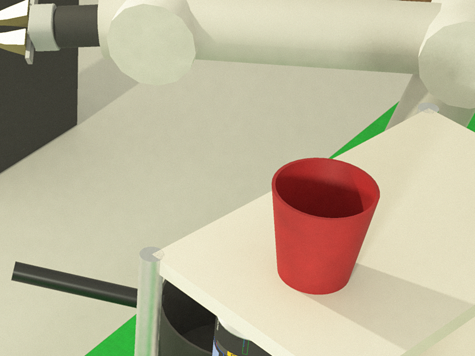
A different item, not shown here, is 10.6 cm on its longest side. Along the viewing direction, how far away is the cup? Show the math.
True size ≈ 11.1 cm
Opposite edges: (289, 286), (336, 160)
Size in the image = √((336 - 289)² + (286 - 160)²) = 134 px
Focal length ≈ 1360 px
Depth = focal length × true size / size in the image = 1360 × 11.1 / 134 = 112.7 cm
